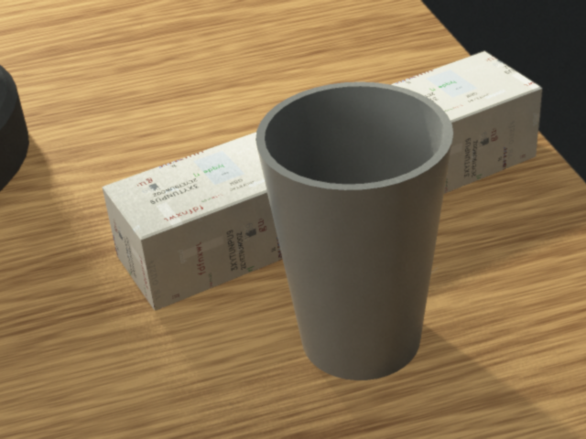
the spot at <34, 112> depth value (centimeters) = 55.8
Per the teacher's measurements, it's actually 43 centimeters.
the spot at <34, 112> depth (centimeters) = 43
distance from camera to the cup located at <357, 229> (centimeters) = 25.9
